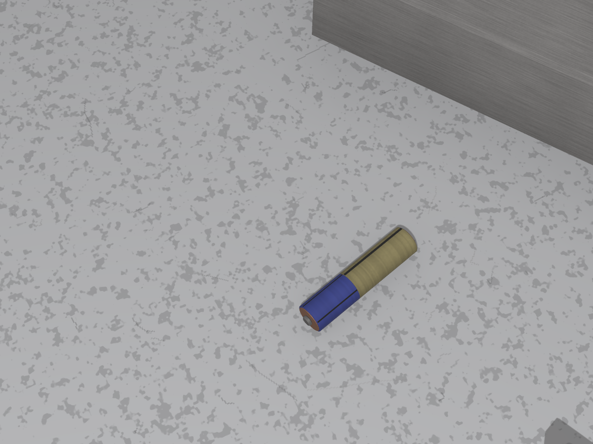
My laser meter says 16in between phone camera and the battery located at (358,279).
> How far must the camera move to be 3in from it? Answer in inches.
13in.
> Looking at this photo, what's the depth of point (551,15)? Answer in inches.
18.9in.
